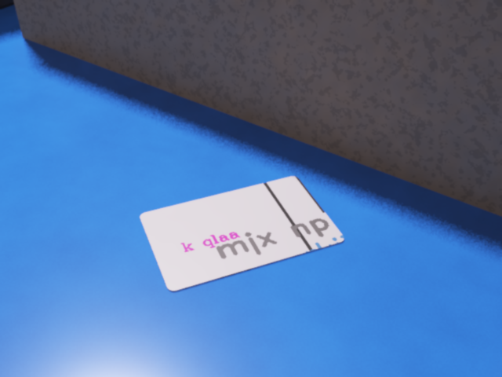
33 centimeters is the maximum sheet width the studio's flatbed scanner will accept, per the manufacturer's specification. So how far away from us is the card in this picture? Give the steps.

True size ≈ 8.6 cm
Opposite edges: (153, 254), (319, 205)
Size in pixels = √((319 - 153)² + (254 - 205)²) = 173 px
Focal length ≈ 580 px
Distance = focal length · true size / size in pixels = 580 · 8.6 / 173 = 28.8 cm
